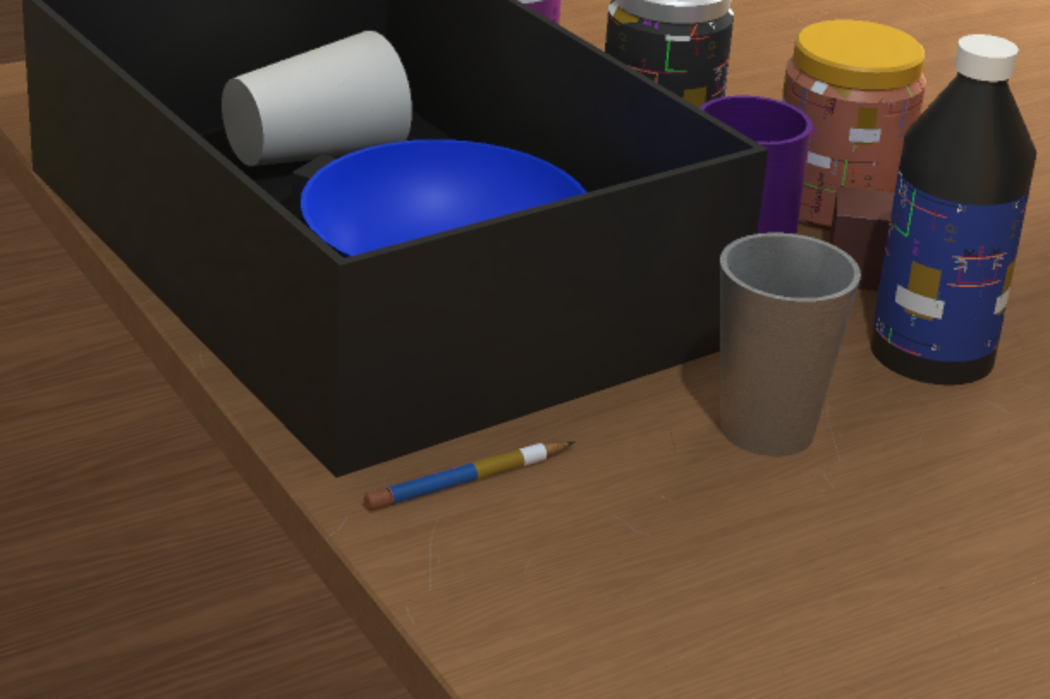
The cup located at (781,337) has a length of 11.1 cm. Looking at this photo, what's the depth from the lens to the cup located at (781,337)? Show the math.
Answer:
Real span ≈ 11.1 cm (as stated)
Edge pixels: (790, 234), (790, 454)
Apparent span = 454 - 234 = 220 px
Focal length ≈ 2030 px
Distance = focal length * real span / apparent span = 2030 * 11.1 / 220 = 102.4 cm
